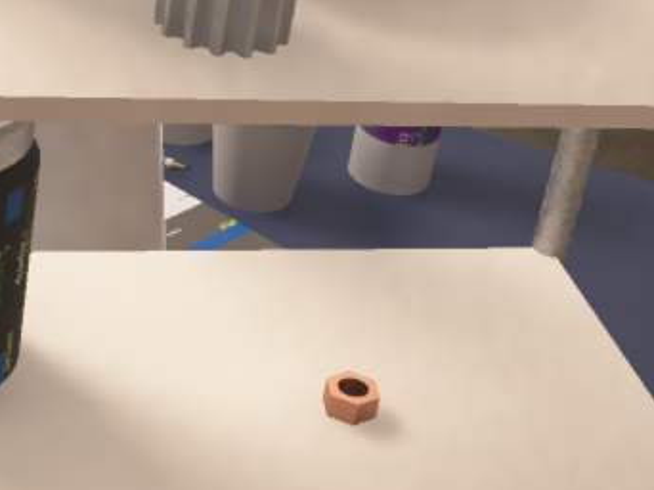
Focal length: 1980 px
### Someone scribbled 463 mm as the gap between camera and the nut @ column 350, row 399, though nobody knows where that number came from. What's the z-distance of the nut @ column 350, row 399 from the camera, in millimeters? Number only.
626

